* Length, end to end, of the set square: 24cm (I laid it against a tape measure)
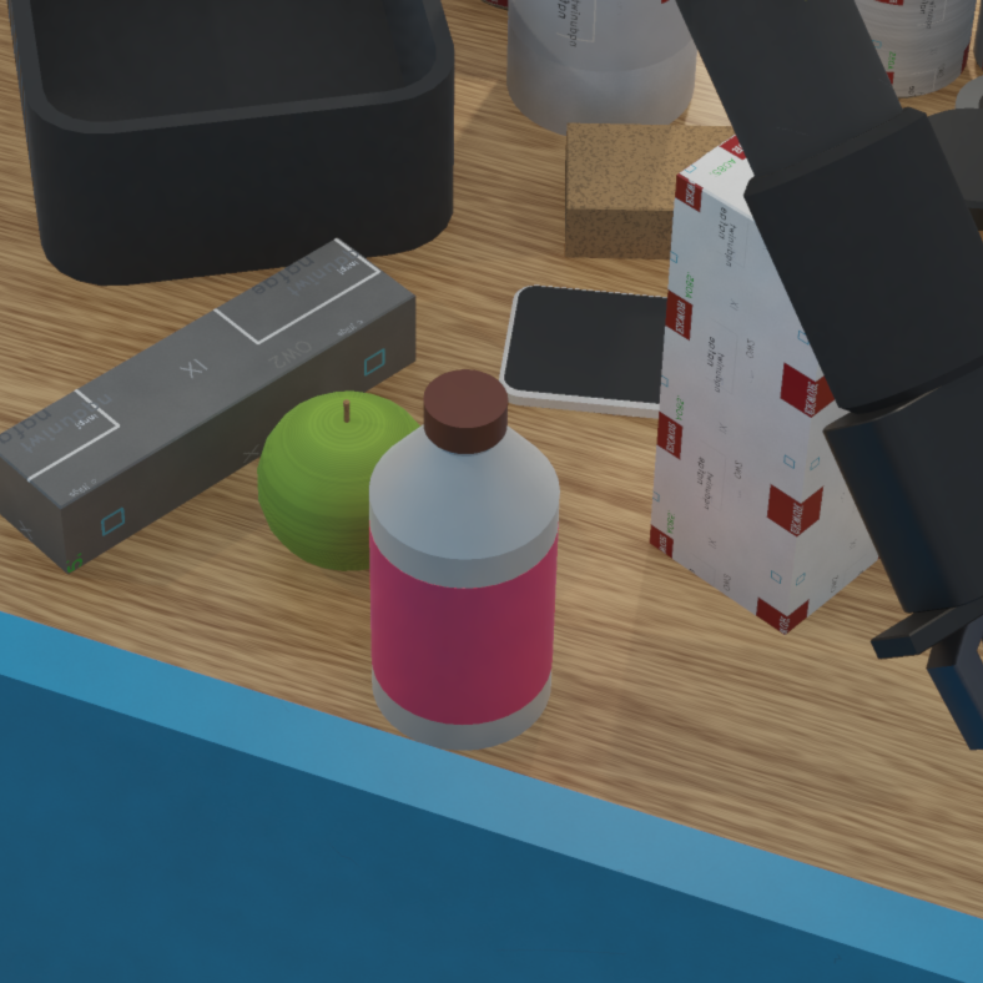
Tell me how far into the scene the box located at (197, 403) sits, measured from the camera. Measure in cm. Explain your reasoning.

Physical size ≈ 19.2 cm
Endpoints: (7, 519), (399, 284)
Size in the image = √((399 - 7)² + (519 - 284)²) = 457 px
Focal length ≈ 3240 px
Distance from the camera = focal length · physical size / size in the image = 3240 · 19.2 / 457 = 136.1 cm
